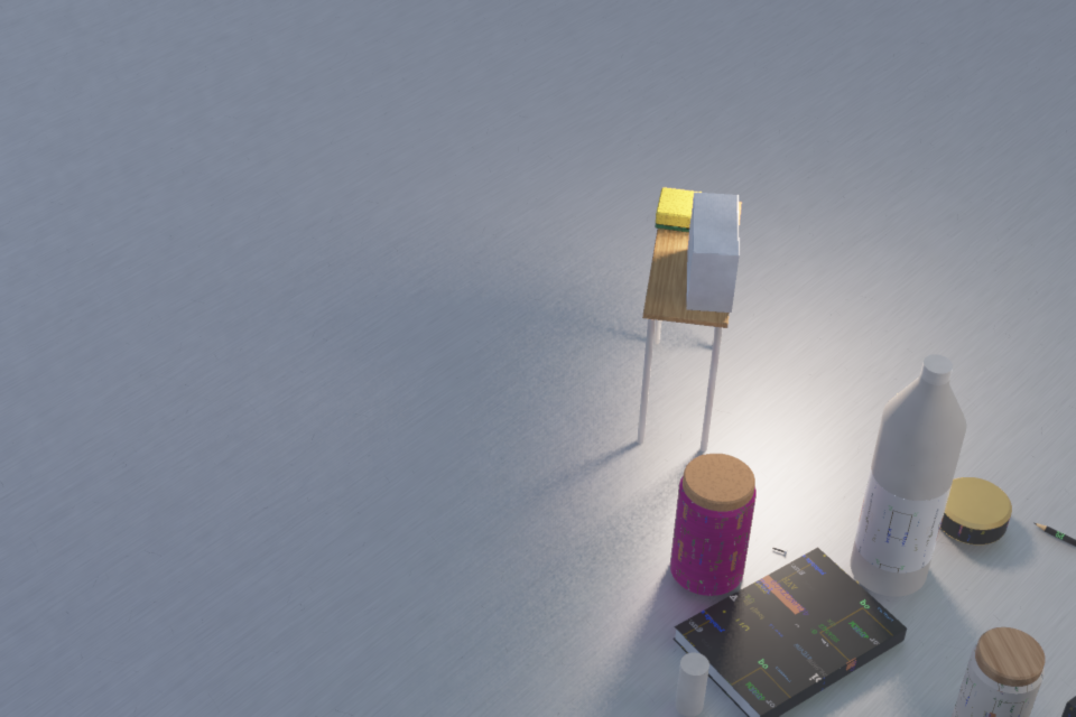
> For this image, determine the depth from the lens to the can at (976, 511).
I'd estimate 1.93 metres.
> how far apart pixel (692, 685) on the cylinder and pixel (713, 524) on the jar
roughly 0.18 metres
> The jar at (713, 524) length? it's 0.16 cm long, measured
It looks closer to 0.16 metres, so I'd double-check that 0.16 cm.
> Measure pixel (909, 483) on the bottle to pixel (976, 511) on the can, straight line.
Around 0.21 metres.
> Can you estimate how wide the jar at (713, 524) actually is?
Approximately 0.08 metres.
